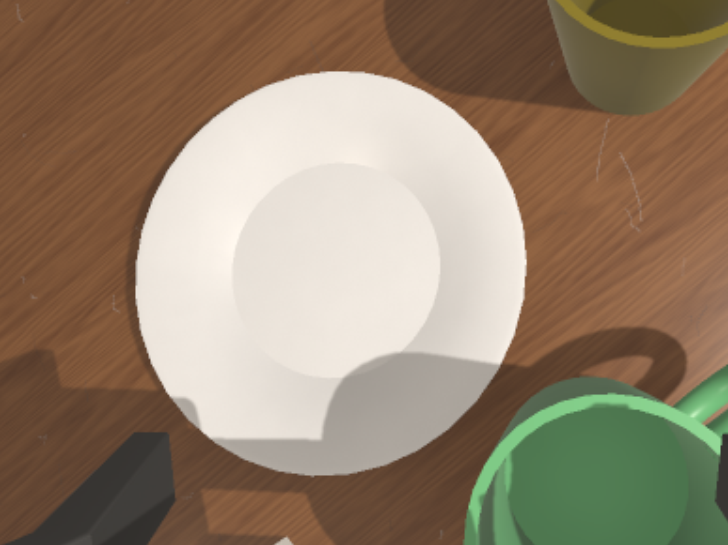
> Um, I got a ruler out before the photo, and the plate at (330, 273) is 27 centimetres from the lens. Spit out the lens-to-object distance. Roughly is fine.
27 centimetres
